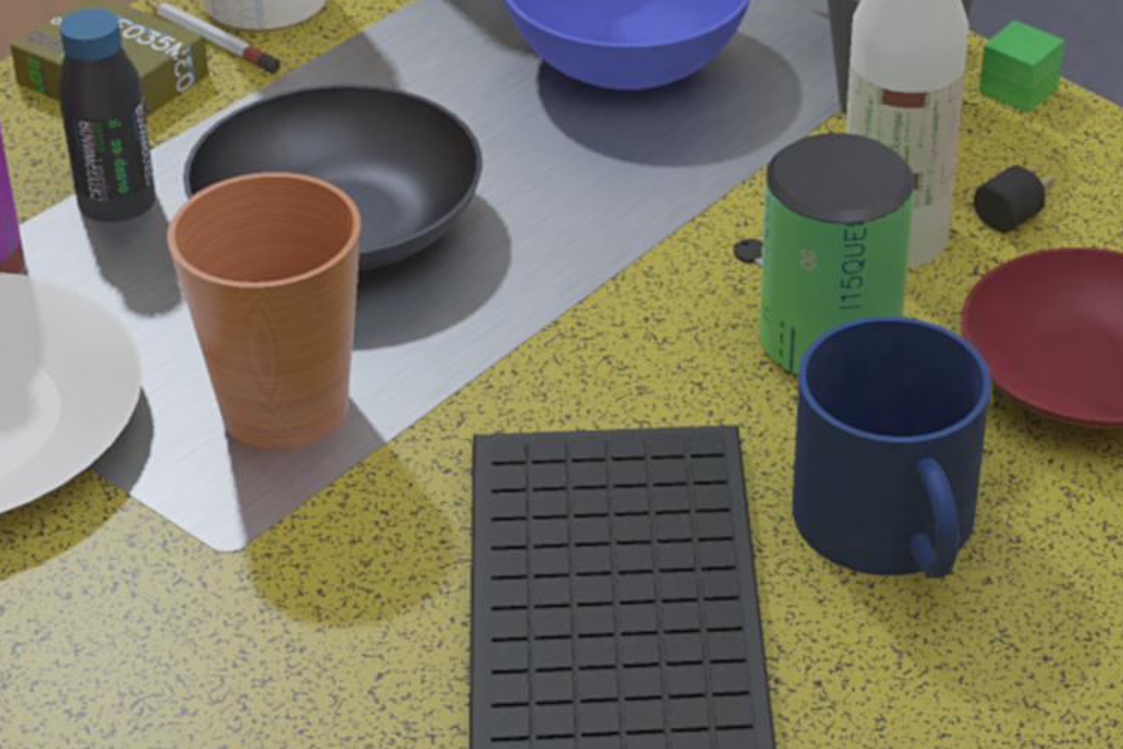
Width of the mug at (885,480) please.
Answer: 8.6 cm
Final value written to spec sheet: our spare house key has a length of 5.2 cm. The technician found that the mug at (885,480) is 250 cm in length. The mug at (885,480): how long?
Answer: 250 cm can't be right. It looks like about 12.2 cm.
